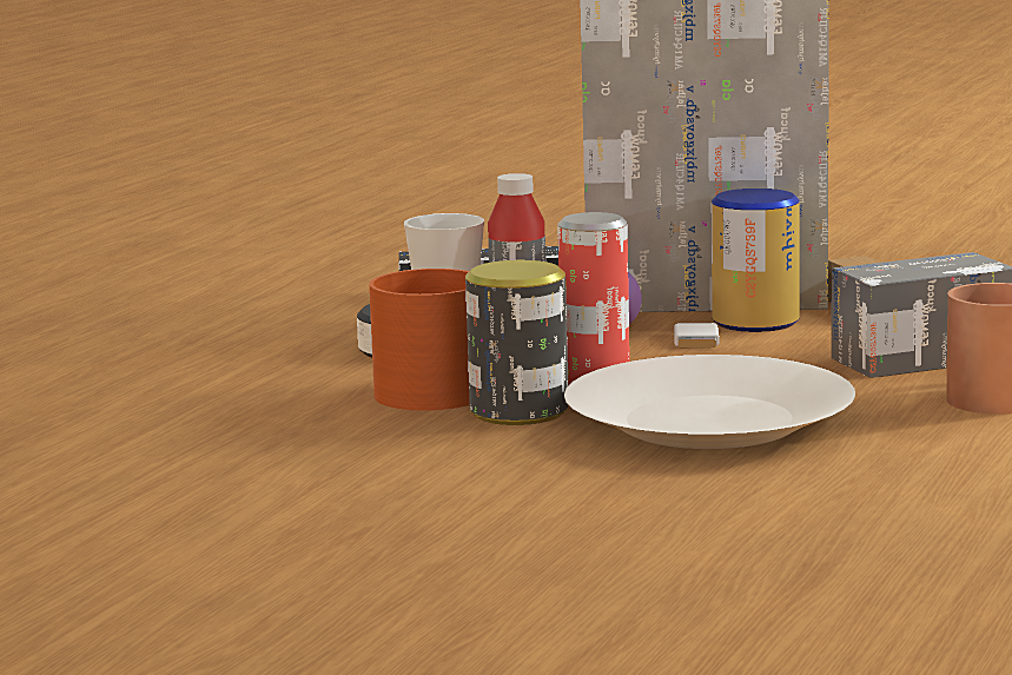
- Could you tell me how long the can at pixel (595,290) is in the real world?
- Maybe 0.12 m.
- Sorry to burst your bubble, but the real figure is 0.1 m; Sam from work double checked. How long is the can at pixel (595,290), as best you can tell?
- 0.1 m, as you mentioned.
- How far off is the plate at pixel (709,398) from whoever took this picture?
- 1.54 m.
